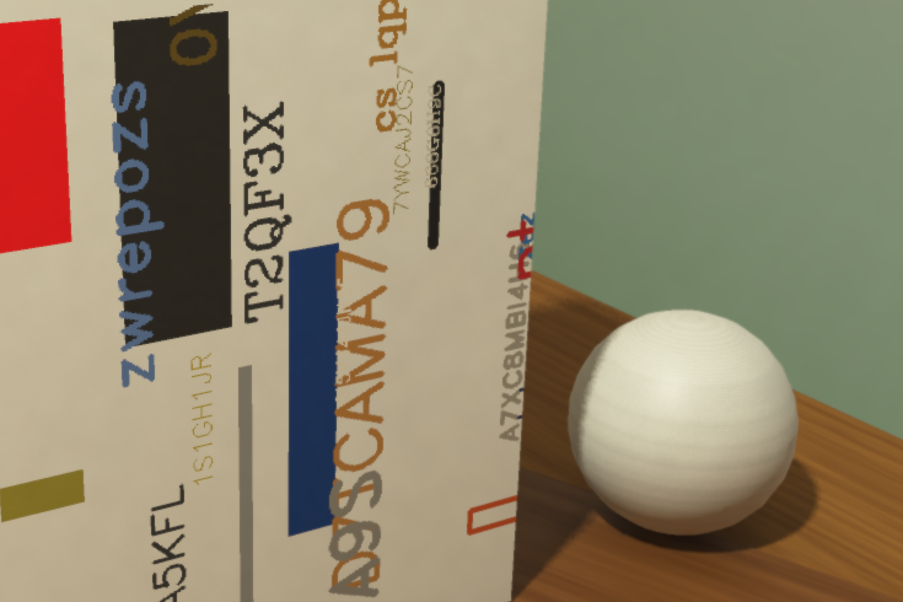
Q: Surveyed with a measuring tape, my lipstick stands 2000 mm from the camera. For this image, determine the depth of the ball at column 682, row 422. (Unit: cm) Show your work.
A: True size ~ 5.5 cm
Opposite edges: (580, 470), (785, 375)
Size in the image = sqrt((785 - 580)**2 + (470 - 375)**2) = 226 px
Focal length ~ 1540 px
Depth = focal length * true size / size in the image = 1540 * 5.5 / 226 = 37.5 cm
